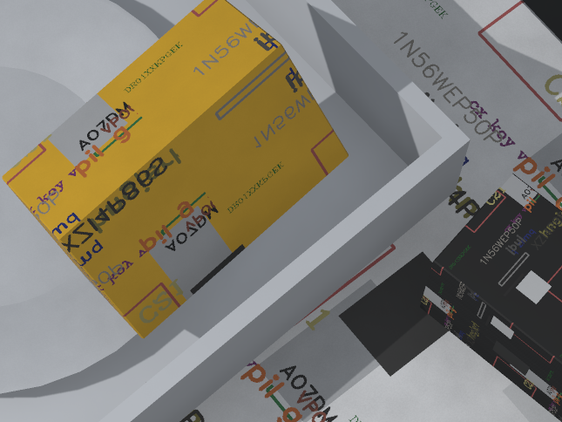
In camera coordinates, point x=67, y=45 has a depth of 111.3 cm.
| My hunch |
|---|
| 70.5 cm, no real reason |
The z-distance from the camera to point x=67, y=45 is 111.3 cm.
